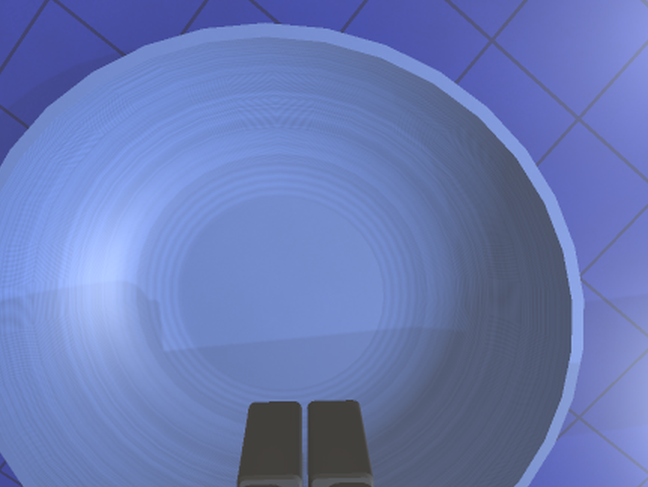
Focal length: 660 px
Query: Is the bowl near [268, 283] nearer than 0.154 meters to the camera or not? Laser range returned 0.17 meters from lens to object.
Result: no
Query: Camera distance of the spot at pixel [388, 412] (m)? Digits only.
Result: 0.175
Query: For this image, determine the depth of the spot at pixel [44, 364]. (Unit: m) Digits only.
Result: 0.156
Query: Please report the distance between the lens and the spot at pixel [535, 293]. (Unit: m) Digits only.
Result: 0.147
